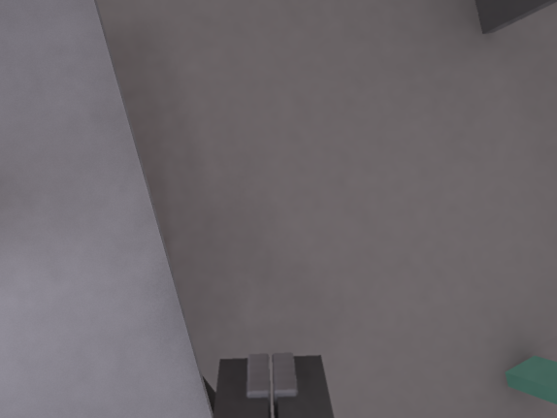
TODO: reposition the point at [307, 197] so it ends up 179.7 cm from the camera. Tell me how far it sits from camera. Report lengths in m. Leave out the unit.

1.321

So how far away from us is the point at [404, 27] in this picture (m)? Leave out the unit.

1.484

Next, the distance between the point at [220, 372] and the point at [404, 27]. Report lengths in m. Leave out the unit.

1.569

